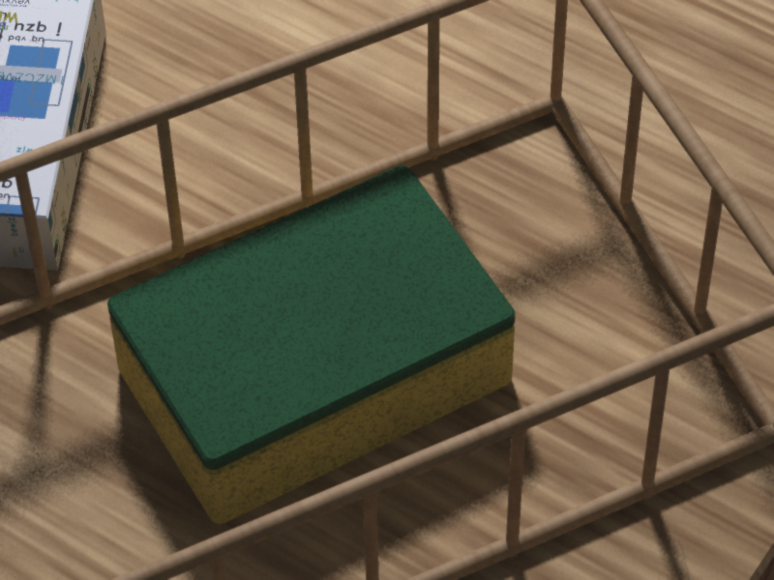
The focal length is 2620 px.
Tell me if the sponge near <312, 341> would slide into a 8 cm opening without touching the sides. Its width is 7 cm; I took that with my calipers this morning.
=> yes
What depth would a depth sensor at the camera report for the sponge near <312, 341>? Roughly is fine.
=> 72 cm
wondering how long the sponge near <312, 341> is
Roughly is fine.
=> 10 cm
